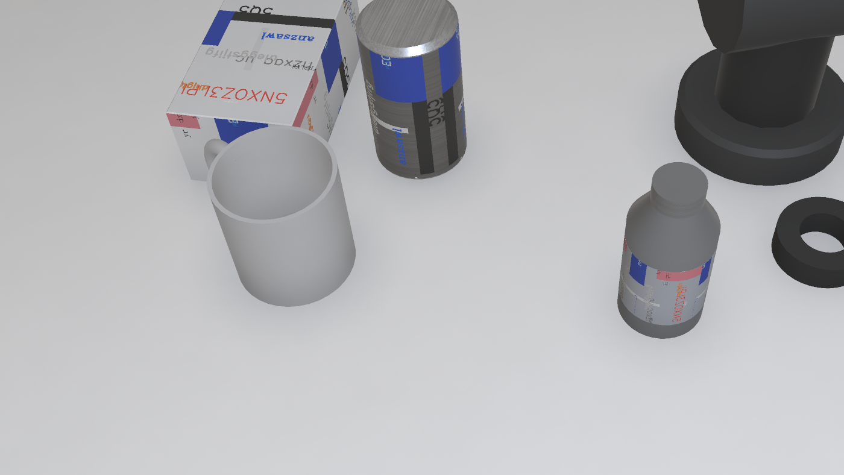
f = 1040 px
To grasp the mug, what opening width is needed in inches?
3.1in

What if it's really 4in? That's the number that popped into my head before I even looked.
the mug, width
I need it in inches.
3.1in

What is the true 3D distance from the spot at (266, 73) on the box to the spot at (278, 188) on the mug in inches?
3.3in

